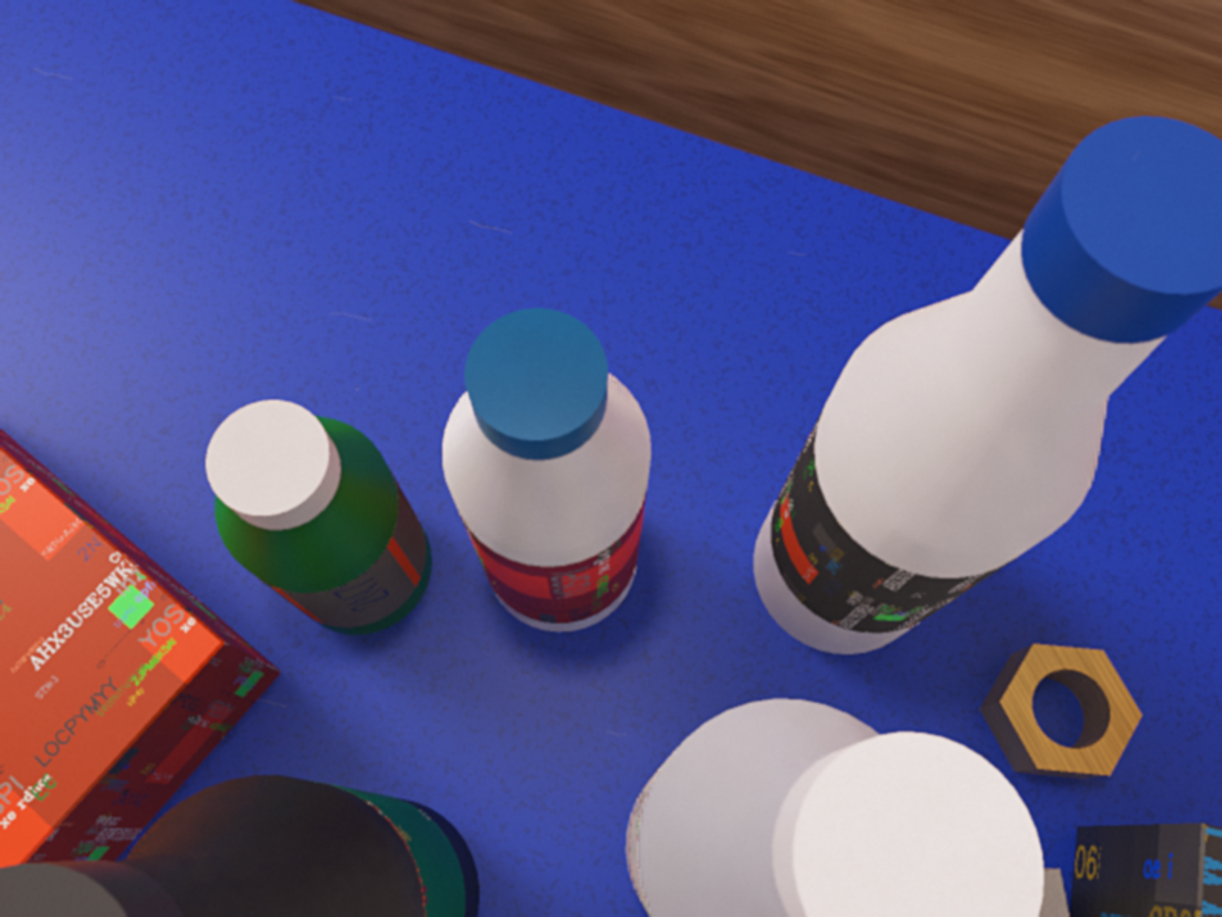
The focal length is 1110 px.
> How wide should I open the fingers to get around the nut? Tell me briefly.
Maybe 4.7 cm.
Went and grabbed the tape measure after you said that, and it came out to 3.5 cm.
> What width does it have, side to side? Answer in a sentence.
It's 3.5 cm, as stated.
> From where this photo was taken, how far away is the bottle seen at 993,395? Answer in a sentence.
The camera is 15.2 cm from the bottle seen at 993,395.
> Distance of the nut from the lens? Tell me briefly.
26.7 cm from the camera.
